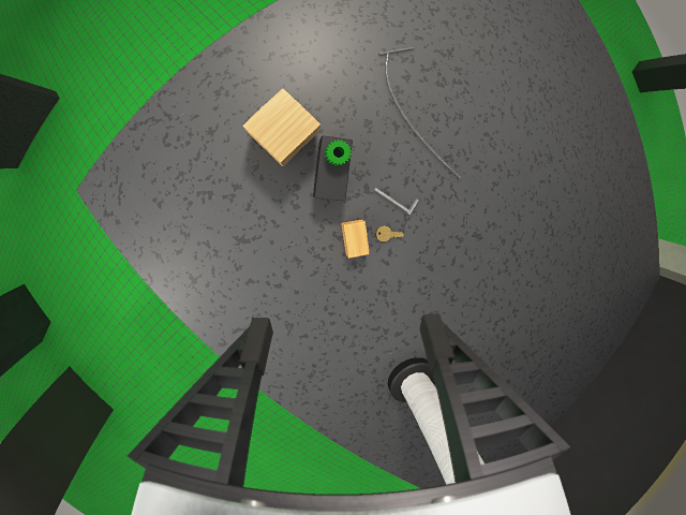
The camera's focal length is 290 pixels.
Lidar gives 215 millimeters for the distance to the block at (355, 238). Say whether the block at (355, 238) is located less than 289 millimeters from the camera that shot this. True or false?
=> True.
